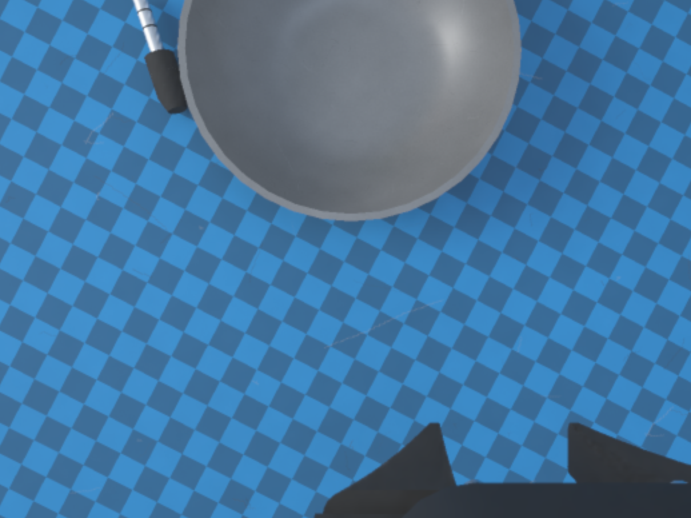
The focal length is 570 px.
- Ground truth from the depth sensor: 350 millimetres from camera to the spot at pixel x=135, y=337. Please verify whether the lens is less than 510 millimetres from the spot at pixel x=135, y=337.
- yes
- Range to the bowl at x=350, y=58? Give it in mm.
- ~341 millimetres
